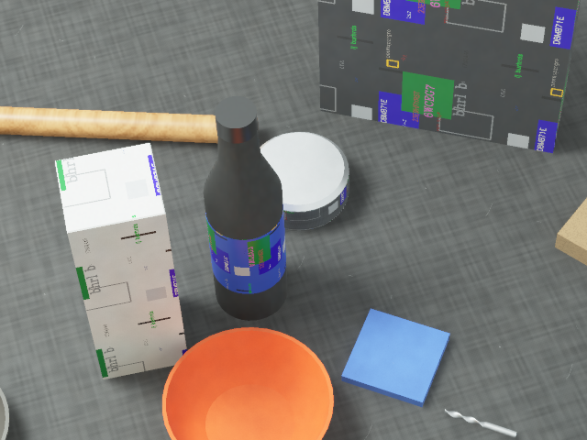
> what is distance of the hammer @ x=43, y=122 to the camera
The hammer @ x=43, y=122 sits about 142.5 centimetres away.
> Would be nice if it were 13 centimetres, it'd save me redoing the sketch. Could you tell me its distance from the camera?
Looks like 142.5 centimetres.
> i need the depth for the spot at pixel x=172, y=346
Around 127.9 centimetres.
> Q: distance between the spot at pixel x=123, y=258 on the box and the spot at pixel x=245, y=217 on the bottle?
Somewhere around 10.1 centimetres.
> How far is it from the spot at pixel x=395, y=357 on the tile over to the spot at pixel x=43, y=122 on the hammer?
That's roughly 38.3 centimetres.
